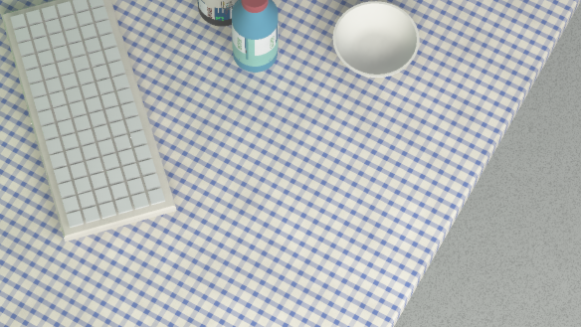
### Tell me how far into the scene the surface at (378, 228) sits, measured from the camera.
6.9 feet.

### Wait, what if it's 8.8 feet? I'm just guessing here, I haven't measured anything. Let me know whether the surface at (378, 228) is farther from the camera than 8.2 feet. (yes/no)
No.

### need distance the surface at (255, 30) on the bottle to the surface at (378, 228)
0.9 feet.

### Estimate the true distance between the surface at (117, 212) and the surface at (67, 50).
0.7 feet.

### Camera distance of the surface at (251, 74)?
7.2 feet.

